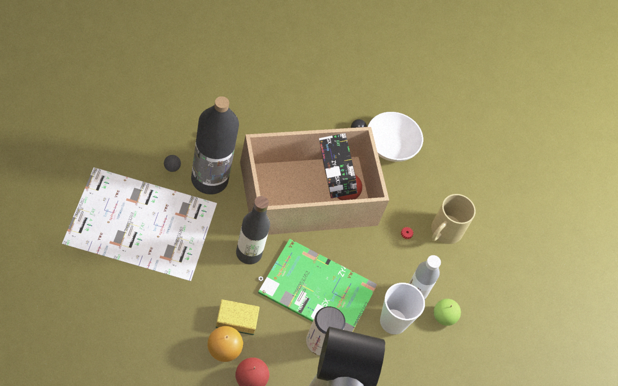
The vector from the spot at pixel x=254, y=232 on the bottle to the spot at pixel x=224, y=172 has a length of 0.2 meters.
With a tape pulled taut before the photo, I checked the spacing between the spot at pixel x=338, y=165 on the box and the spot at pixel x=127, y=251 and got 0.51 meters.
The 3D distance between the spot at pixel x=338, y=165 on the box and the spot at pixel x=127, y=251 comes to 0.51 meters.
